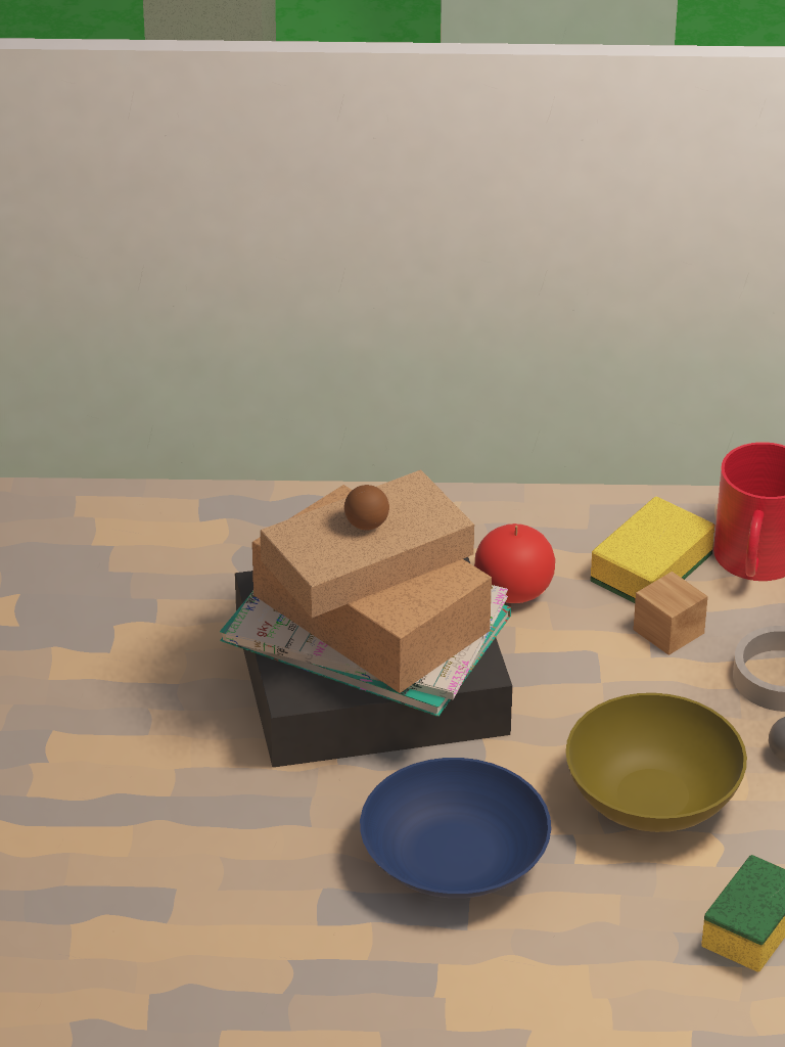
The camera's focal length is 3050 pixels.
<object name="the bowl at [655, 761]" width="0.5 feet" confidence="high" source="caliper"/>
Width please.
0.5 feet
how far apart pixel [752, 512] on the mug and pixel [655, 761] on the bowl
0.9 feet
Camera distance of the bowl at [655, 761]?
8.7 feet
